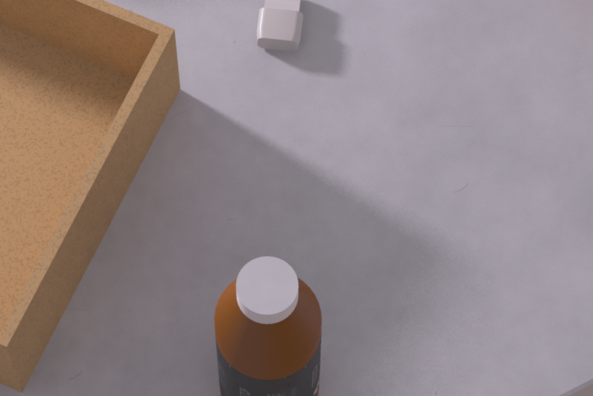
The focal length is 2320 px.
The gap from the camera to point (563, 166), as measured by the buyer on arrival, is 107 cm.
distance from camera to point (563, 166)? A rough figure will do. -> The camera is 107 cm from point (563, 166).
